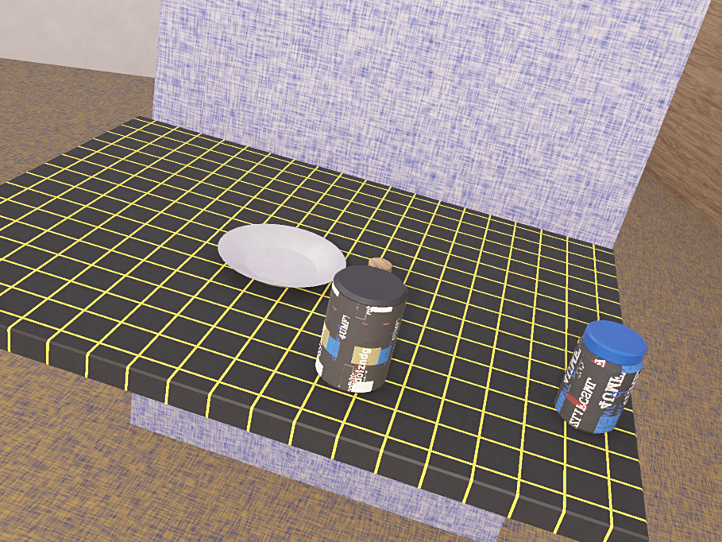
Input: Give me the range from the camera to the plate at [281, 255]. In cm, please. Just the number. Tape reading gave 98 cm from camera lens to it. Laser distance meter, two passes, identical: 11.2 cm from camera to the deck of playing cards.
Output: 98
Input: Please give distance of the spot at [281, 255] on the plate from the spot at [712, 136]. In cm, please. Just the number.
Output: 338.8
